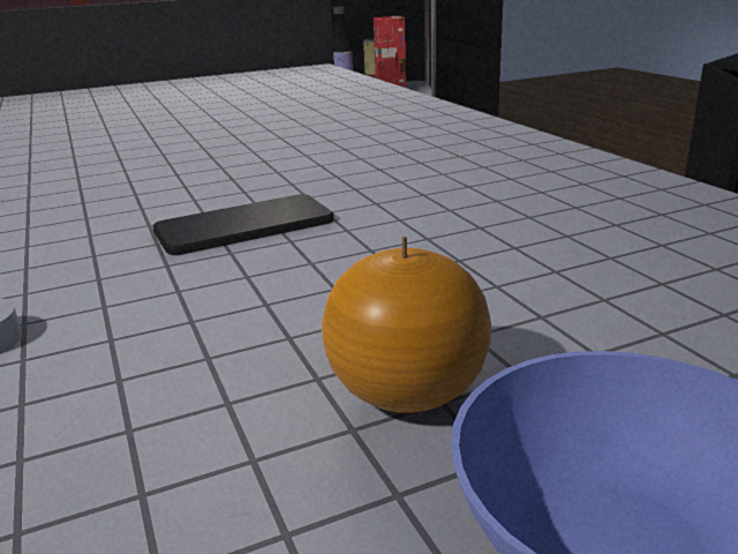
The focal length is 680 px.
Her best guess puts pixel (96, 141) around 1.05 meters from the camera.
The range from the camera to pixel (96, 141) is 0.9 meters.
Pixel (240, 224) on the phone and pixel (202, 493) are 0.31 meters apart.
